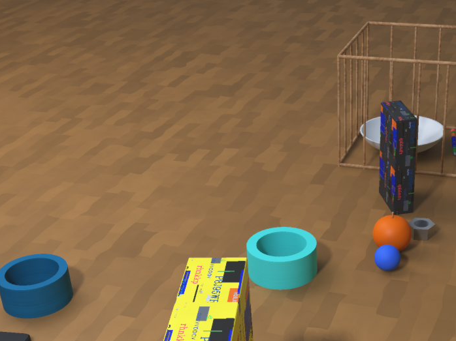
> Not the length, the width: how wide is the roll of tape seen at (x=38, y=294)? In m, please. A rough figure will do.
0.1
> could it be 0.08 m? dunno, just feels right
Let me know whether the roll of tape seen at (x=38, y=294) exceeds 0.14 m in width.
no
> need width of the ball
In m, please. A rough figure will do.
0.04
